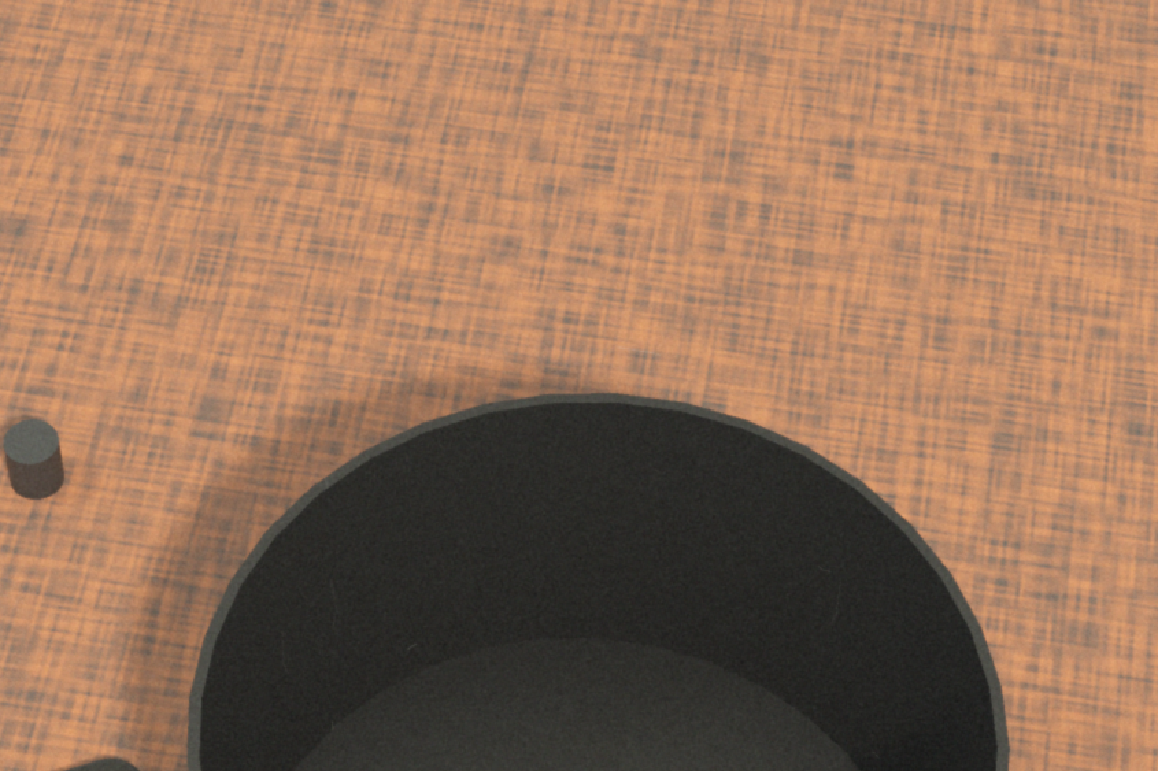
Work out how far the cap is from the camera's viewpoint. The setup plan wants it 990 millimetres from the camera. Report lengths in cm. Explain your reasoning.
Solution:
Actual size ≈ 1.6 cm
Opposite edges: (6, 464), (60, 454)
Apparent size = √((60 - 6)² + (464 - 454)²) = 55 px
Focal length ≈ 3240 px
Distance from the camera = focal length · actual size / apparent size = 3240 · 1.6 / 55 = 94.3 cm
